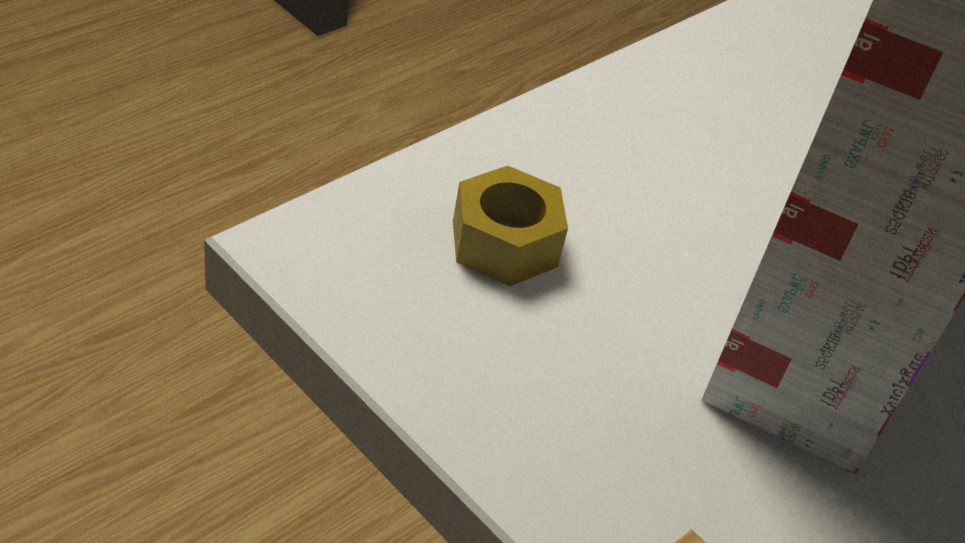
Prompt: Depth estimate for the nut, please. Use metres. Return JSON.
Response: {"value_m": 0.459}

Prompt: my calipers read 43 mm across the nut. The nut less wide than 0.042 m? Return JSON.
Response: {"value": false}

